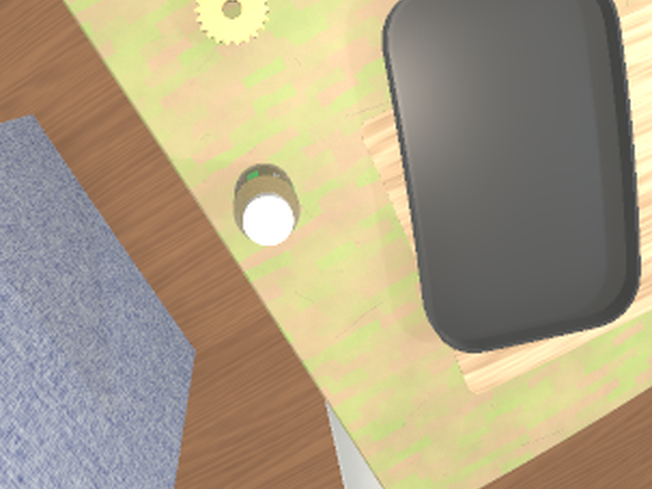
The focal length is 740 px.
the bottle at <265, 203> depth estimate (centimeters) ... 43.2
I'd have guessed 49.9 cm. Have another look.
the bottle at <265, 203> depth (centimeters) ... 43.2
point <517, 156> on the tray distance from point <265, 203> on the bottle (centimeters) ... 21.2
